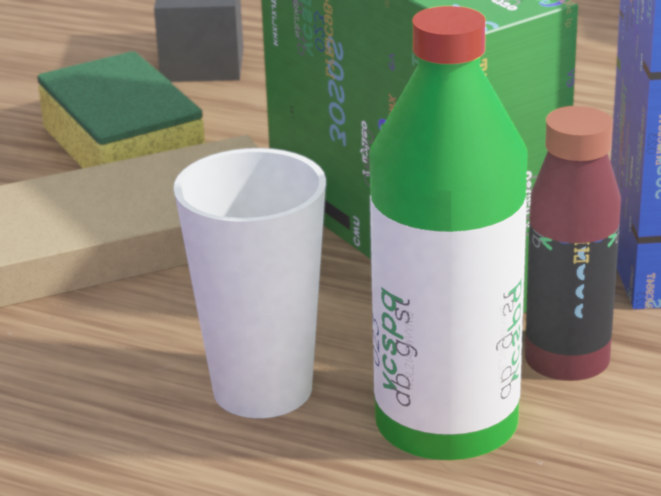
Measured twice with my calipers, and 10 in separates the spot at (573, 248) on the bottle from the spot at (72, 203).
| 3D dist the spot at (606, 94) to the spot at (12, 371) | 15 in |
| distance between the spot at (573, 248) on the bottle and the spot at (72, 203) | 10 in |
